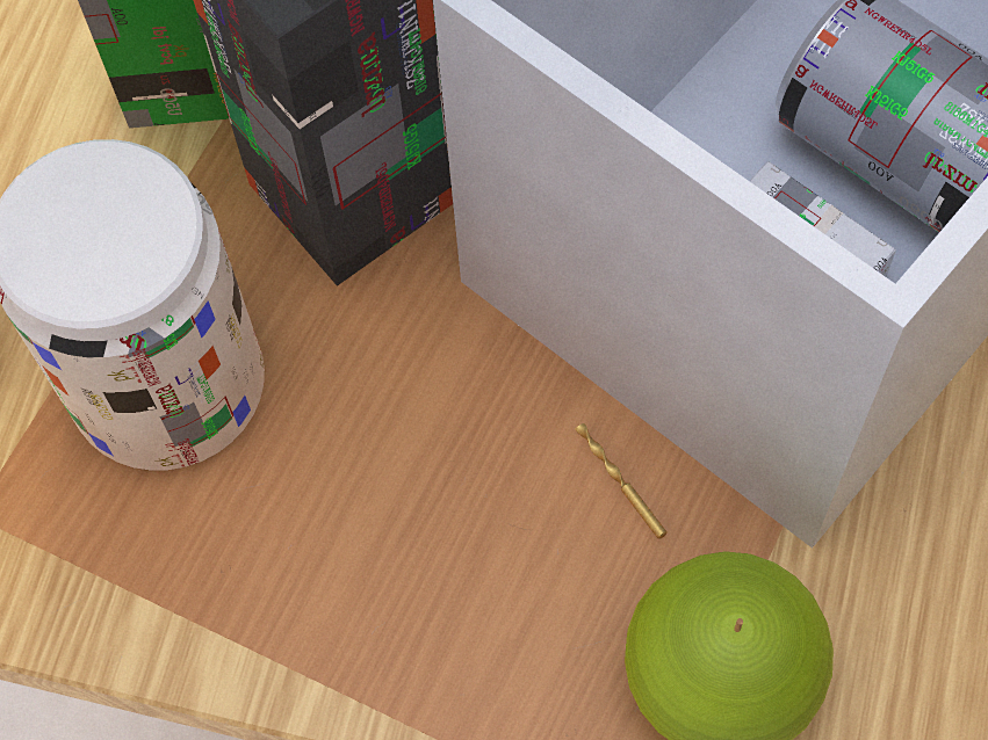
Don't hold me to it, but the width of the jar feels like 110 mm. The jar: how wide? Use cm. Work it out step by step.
Distance ≈ 70.5 cm
Edge pixels: (38, 362), (224, 246)
Apparent span = √((224 − 38)² + (362 − 246)²) = 219 px
Focal length ≈ 1830 px
True span = distance × apparent span / focal length = 70.5 × 219 / 1830 = 8.4 cm
